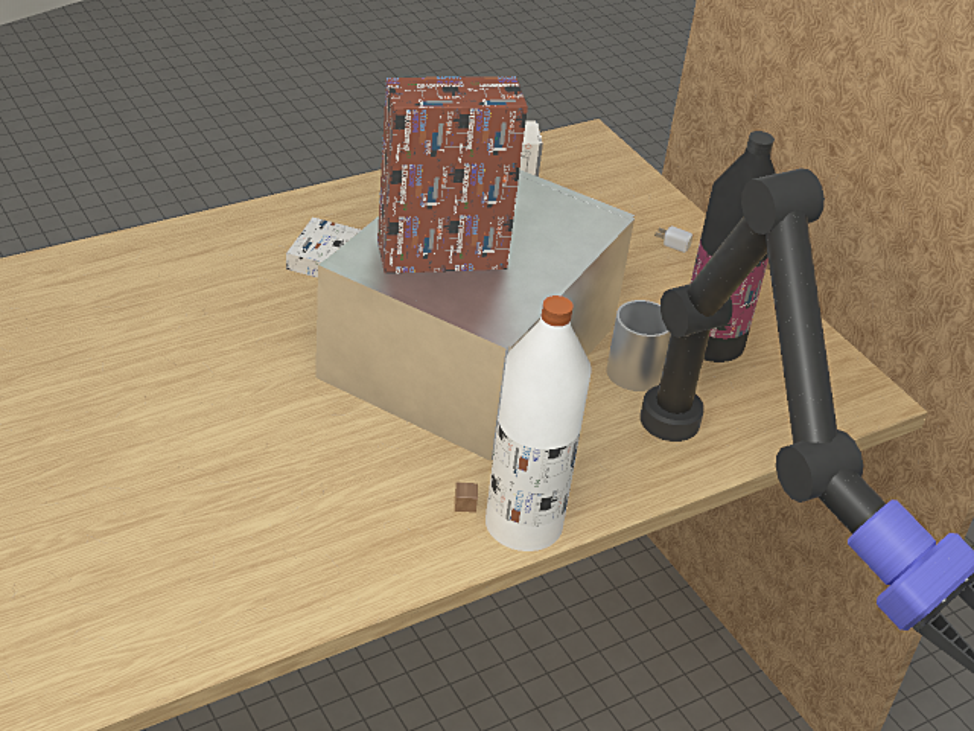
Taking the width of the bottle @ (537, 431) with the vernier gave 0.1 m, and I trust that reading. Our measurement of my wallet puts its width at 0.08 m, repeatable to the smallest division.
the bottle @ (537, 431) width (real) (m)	0.1
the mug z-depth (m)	2.17
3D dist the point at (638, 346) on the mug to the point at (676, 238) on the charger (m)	0.39
